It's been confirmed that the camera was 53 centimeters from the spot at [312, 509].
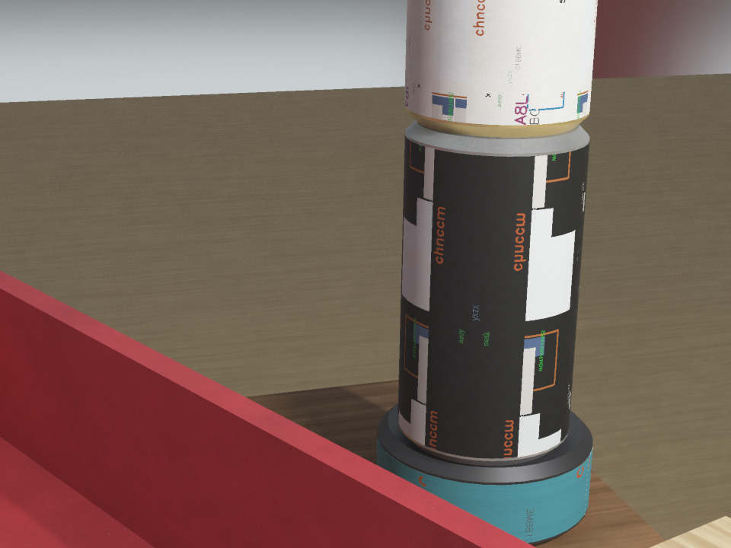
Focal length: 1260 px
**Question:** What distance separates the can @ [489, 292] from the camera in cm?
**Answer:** approx. 60.3 centimeters

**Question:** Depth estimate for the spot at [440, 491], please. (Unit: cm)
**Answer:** approx. 64.1 centimeters

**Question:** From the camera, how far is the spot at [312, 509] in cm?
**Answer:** 53 centimeters

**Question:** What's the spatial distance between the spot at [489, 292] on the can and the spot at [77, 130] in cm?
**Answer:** approx. 540.6 centimeters

